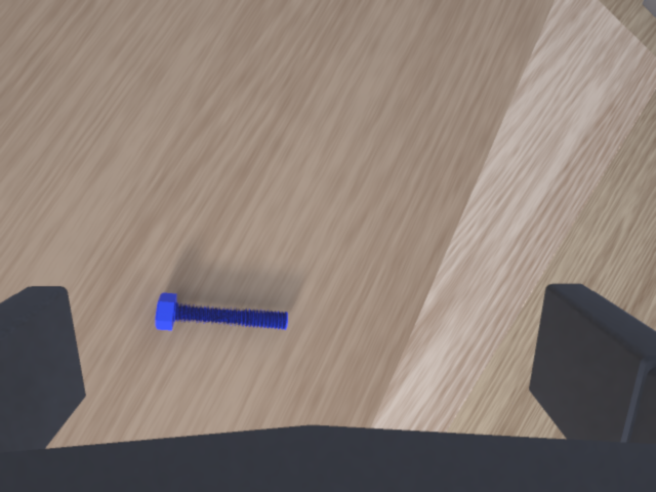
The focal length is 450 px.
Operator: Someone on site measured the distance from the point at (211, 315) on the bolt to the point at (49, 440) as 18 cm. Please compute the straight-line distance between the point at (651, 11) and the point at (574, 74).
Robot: I get 146.2 cm.
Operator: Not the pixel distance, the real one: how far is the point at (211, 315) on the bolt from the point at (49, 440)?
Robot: It comes to 18 cm.
